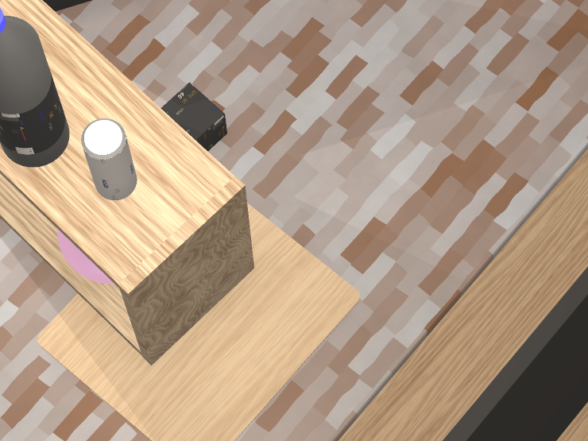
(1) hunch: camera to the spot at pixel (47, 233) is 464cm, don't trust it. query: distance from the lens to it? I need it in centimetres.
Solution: 240
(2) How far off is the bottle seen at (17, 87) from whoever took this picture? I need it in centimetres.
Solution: 193
